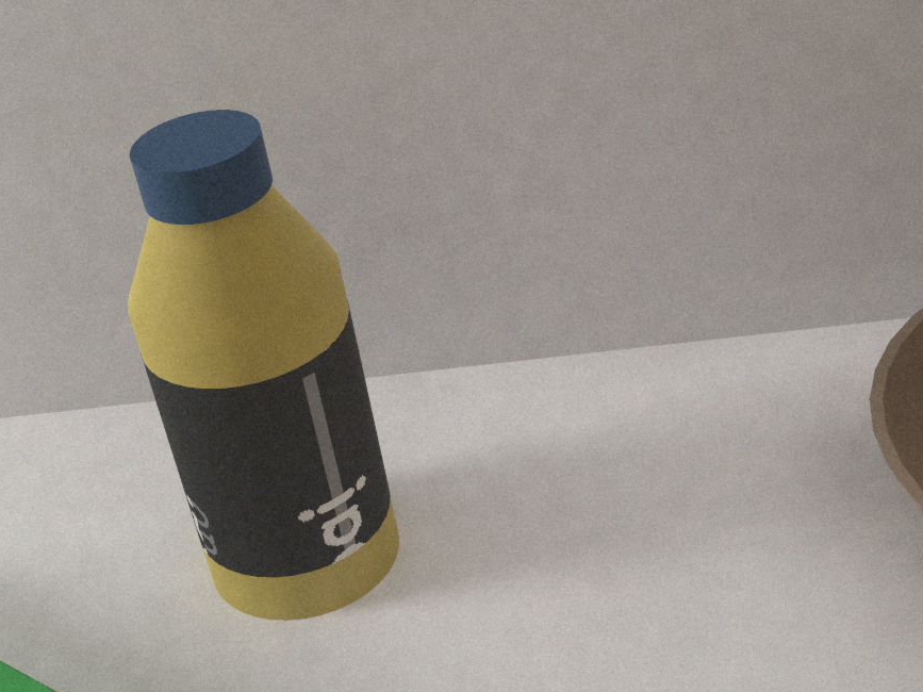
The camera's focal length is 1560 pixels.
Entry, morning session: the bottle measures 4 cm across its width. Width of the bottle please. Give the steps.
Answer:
True span = 4.0 cm (given)
Answer: 4.0 cm
